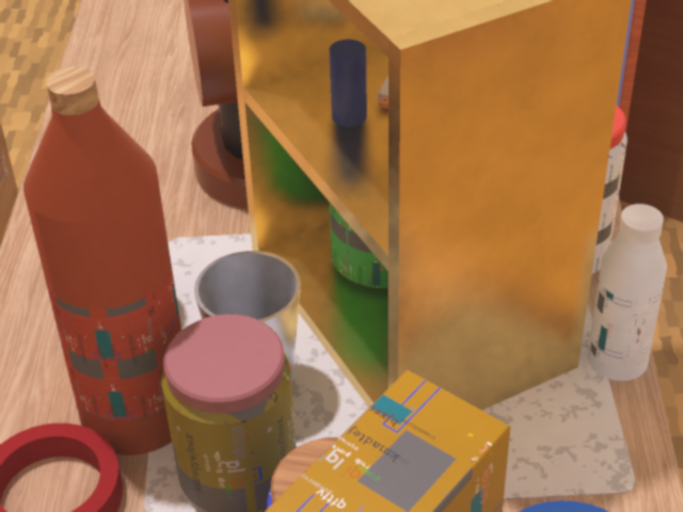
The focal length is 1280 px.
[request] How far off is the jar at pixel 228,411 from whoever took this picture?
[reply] Depth: 84.8 cm.
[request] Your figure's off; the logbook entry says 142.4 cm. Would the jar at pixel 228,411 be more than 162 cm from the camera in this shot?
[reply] nope
